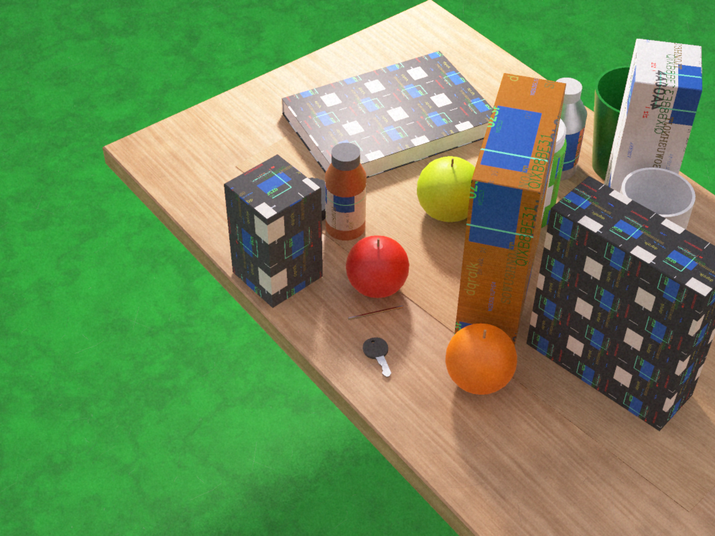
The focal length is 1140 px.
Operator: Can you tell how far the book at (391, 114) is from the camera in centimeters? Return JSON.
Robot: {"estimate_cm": 135.7}
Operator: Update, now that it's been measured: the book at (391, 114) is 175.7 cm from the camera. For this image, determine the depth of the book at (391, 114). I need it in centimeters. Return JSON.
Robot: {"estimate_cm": 175.7}
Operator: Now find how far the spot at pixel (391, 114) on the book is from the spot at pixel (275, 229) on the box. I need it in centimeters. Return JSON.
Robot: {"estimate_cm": 40.9}
